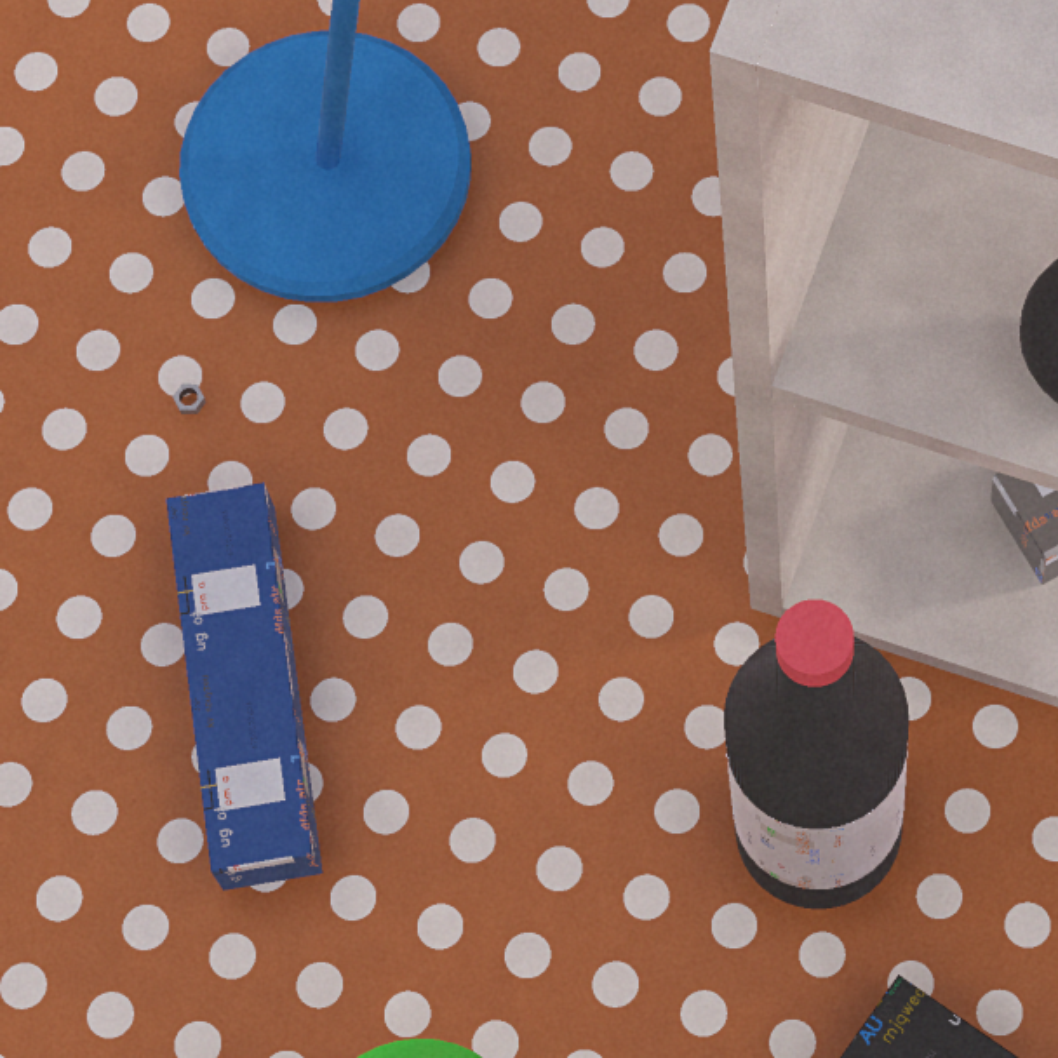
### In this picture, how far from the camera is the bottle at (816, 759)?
154 cm

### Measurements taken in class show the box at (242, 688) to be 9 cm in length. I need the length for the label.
9 cm

